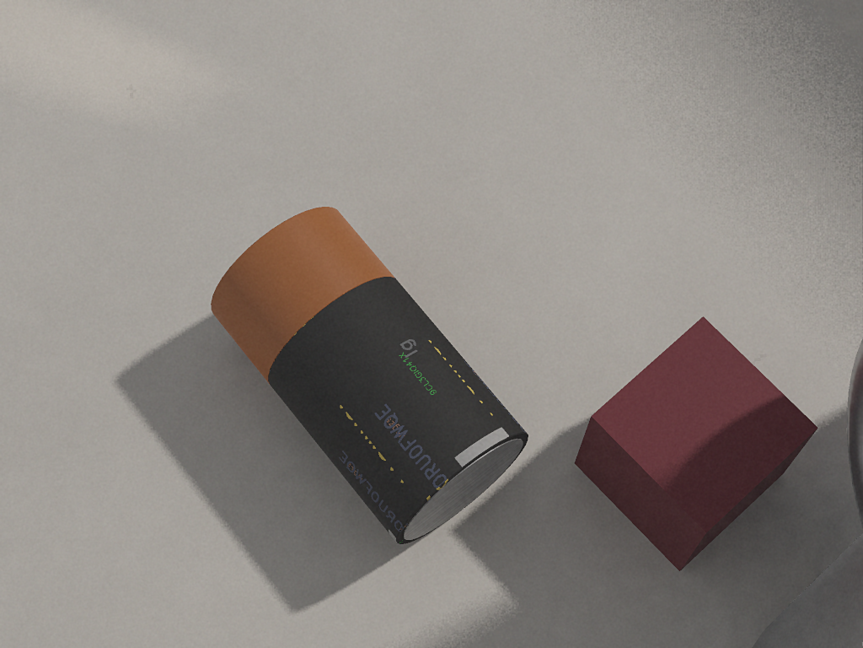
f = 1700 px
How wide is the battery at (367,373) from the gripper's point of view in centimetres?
Approximately 3.2 cm.
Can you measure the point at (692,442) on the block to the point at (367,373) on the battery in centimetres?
Approximately 6.3 cm.
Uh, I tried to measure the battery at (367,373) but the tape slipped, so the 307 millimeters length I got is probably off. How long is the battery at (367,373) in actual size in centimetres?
Approximately 6.7 cm.
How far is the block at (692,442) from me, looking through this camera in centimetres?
Approximately 31.9 cm.
